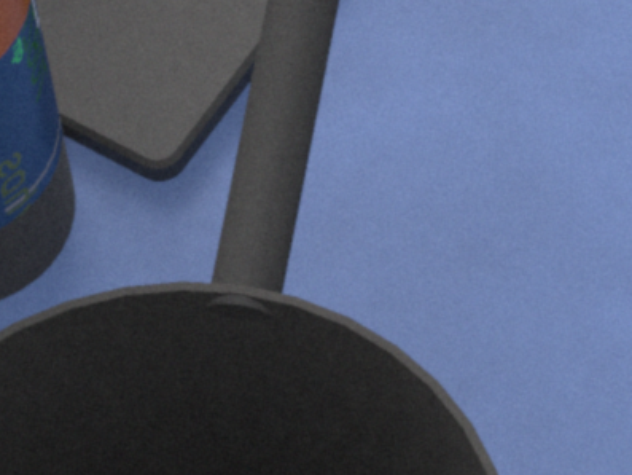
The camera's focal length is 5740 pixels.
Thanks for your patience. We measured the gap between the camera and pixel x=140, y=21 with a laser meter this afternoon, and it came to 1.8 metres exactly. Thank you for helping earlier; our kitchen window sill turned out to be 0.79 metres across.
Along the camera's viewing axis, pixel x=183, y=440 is 1.7 metres out.
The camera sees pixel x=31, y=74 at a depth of 1.7 metres.
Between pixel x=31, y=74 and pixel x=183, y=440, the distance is 0.1 metres.
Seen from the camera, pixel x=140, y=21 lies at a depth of 1.8 metres.
